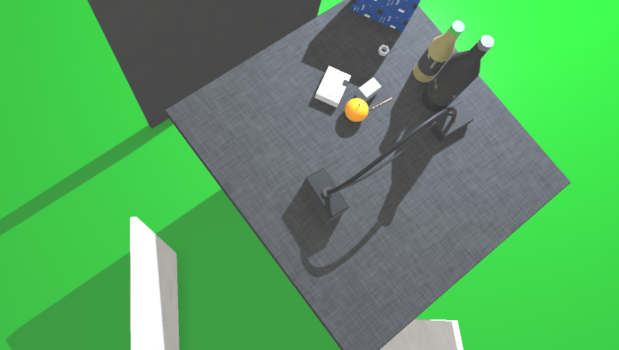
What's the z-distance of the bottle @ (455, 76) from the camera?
Approximately 1163 millimetres.
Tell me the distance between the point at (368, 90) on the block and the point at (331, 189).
approx 306 millimetres
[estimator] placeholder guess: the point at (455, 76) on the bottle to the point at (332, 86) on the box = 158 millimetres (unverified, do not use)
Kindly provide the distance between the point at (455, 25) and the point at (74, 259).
About 1415 millimetres.
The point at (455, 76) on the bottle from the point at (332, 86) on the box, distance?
I get 309 millimetres.
